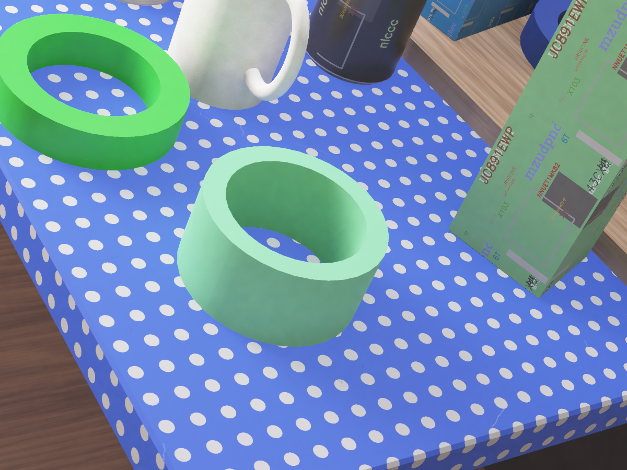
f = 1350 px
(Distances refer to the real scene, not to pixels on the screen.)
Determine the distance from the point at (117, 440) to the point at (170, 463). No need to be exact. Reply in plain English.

94cm or so.

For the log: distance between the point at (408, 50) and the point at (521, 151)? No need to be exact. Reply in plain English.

Around 20cm, point to point.

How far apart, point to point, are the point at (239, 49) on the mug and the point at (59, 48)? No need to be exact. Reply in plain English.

That's roughly 10cm.

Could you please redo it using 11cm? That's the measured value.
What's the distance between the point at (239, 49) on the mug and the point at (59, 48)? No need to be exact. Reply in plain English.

I get 11cm.

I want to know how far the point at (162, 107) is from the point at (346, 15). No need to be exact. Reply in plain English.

Straight line: 17cm.

